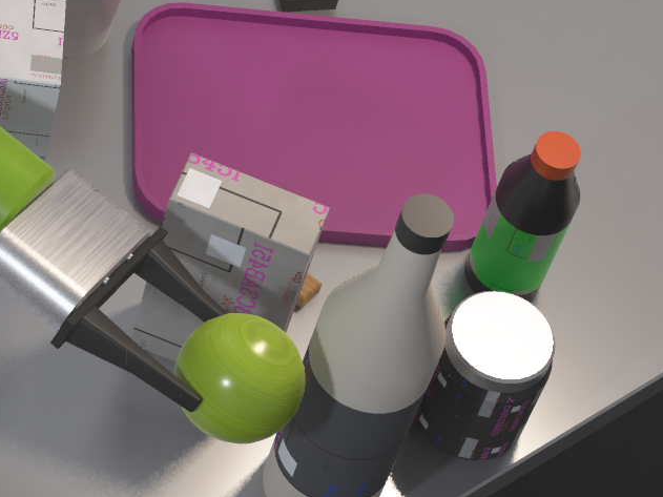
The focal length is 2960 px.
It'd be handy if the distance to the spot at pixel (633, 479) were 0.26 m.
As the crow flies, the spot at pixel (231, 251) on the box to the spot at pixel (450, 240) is 0.24 m.
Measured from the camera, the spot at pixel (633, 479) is 2.78 m away.
